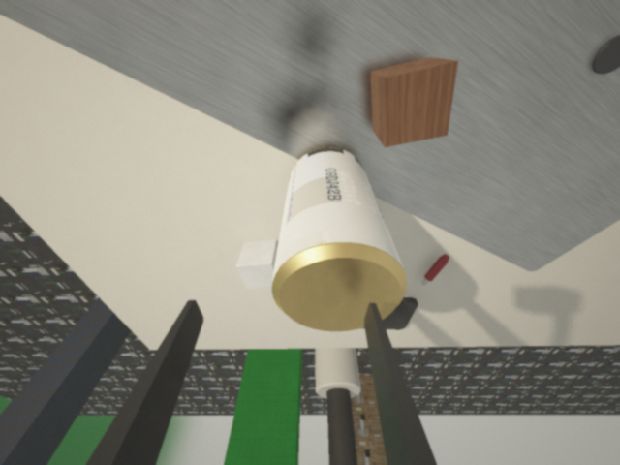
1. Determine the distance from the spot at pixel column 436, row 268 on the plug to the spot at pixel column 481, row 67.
18.6 cm
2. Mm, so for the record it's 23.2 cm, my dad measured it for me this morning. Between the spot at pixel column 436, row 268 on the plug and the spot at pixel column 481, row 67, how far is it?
23.2 cm
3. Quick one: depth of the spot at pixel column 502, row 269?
34.6 cm
